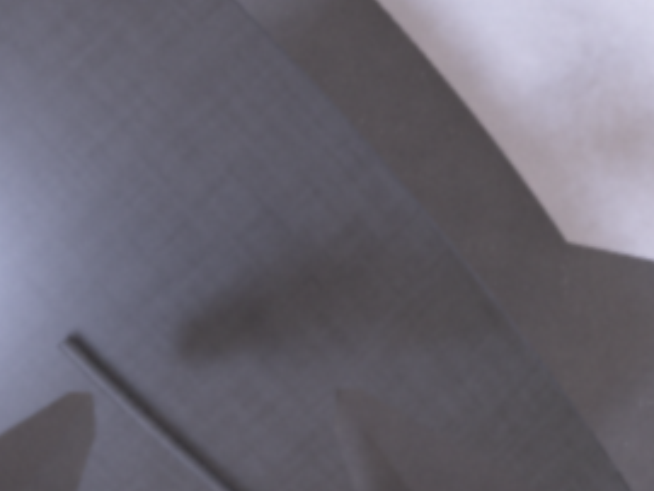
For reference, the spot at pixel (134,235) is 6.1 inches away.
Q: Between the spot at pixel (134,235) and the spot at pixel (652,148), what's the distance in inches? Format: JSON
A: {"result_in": 18.8}
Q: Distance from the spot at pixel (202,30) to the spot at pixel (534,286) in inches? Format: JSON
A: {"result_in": 27.7}
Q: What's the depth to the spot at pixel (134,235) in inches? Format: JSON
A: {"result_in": 6.1}
